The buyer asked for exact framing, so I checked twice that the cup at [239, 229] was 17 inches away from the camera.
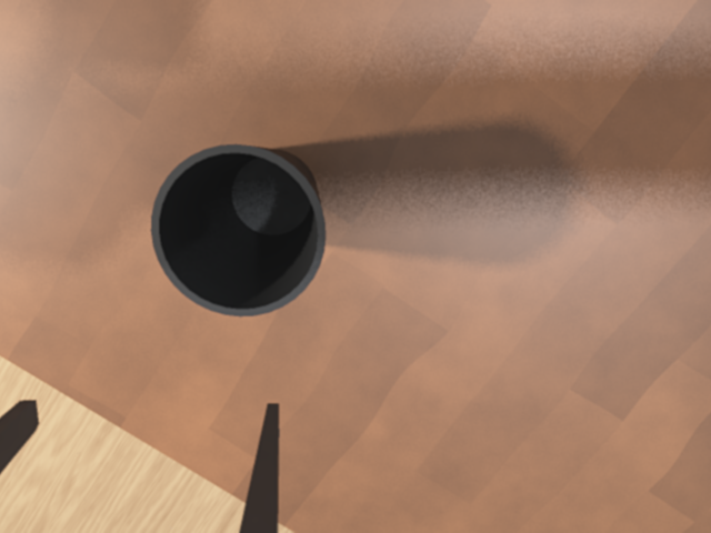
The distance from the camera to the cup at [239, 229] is 17 inches.
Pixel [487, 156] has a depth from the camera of 17.1 inches.
